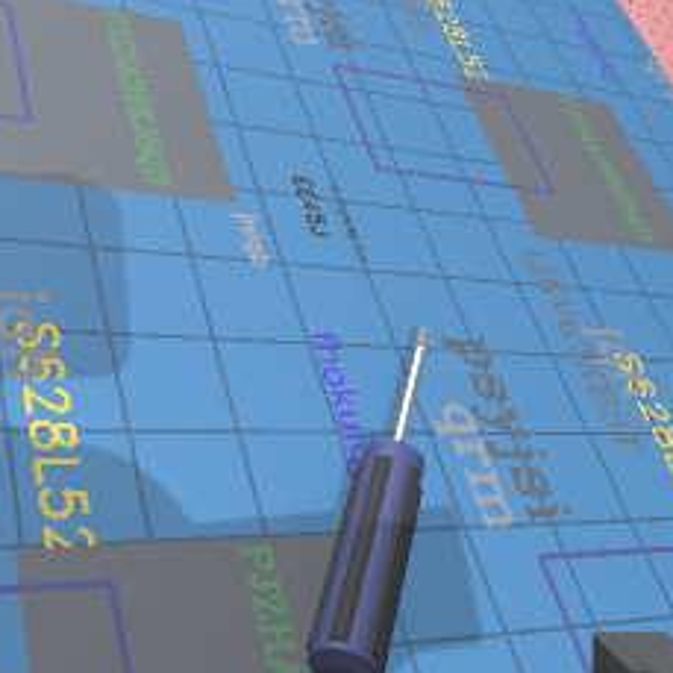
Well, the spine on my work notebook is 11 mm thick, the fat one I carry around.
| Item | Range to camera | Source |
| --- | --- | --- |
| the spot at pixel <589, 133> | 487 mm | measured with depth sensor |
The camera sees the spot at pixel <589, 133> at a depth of 487 mm.
